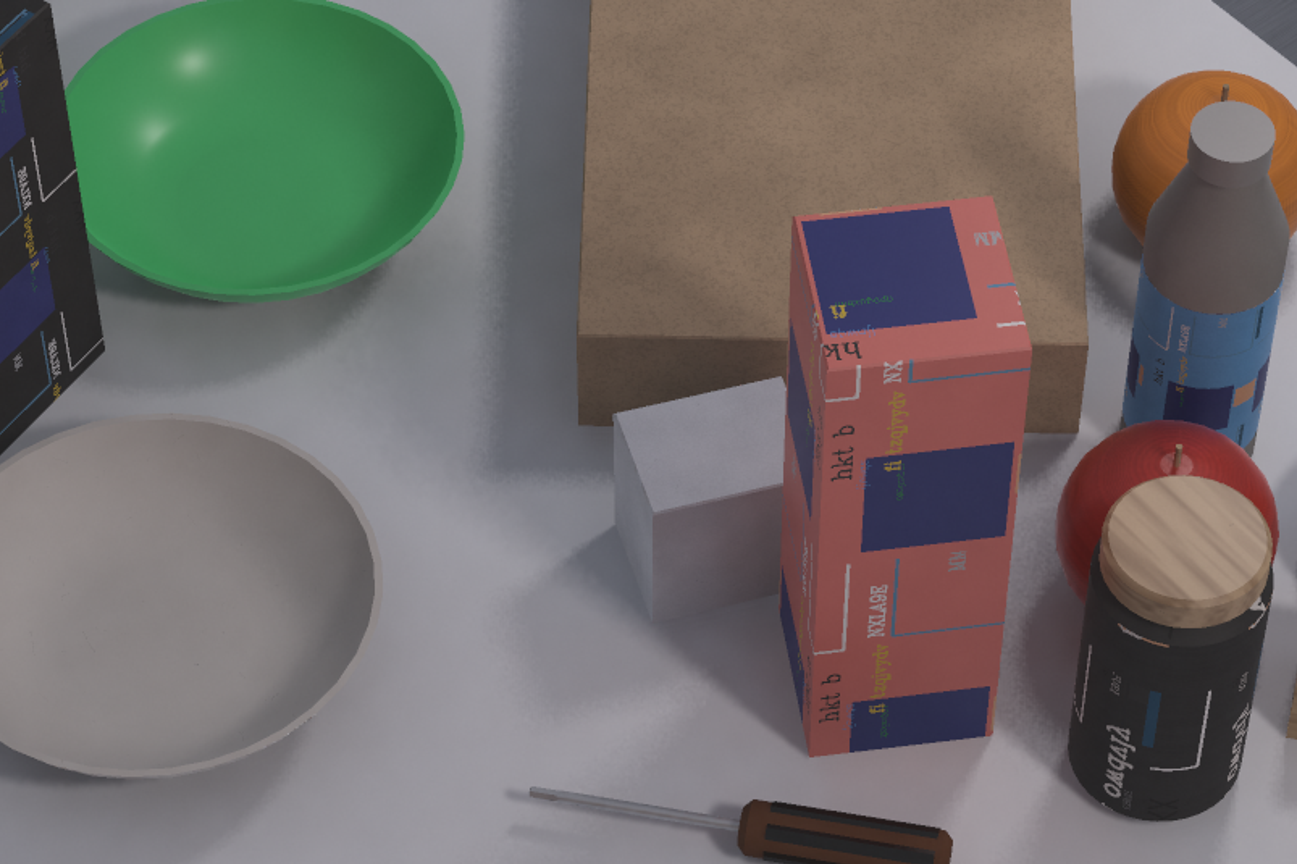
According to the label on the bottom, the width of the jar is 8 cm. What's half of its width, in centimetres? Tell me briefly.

It works out to 4 cm.

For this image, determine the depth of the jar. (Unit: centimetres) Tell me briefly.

The camera is separated from the jar by 192 cm.

